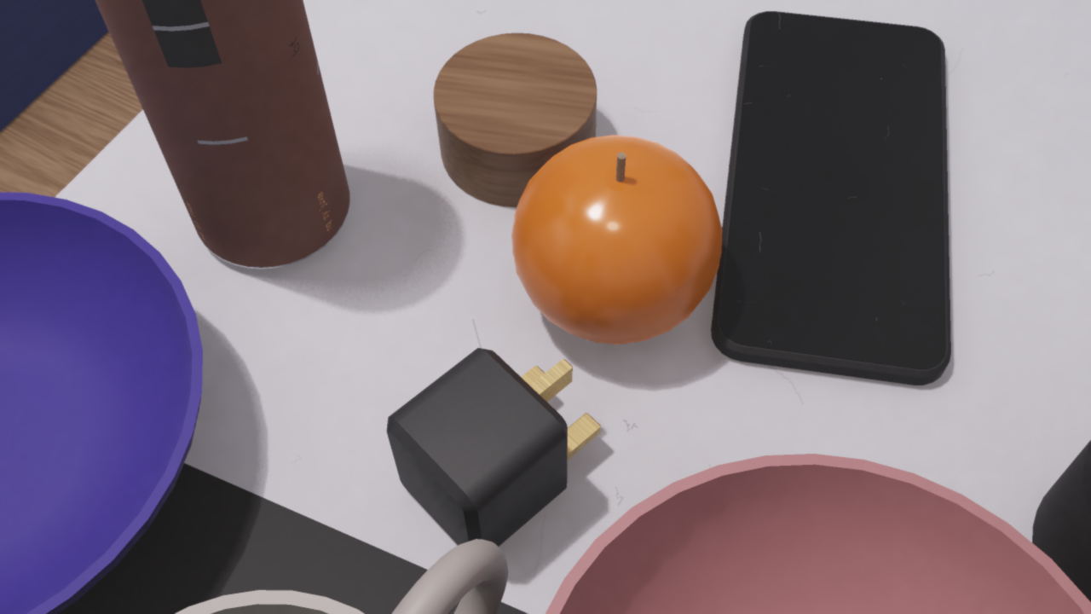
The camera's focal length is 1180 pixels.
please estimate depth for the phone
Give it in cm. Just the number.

39

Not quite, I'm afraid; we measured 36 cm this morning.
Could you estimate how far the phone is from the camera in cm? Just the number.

36

